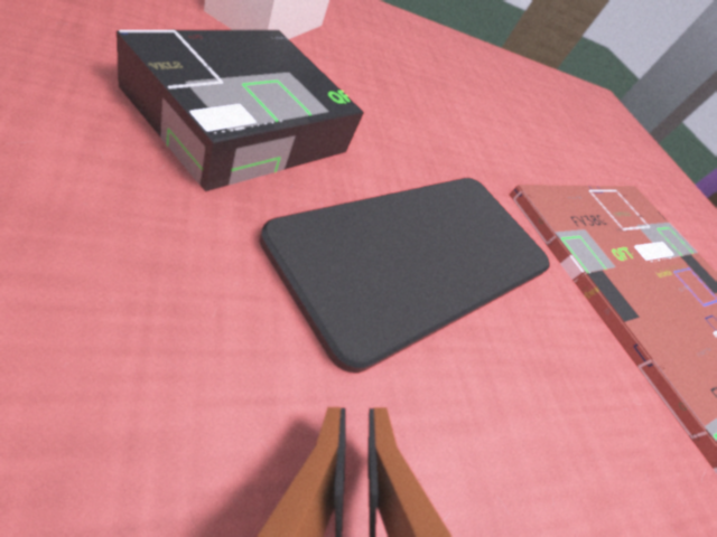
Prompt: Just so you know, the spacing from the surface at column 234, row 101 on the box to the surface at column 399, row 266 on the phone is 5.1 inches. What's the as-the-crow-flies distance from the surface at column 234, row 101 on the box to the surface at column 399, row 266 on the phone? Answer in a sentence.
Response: I get 5.1 inches.

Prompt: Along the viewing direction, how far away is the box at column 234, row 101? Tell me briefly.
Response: 9.1 inches.

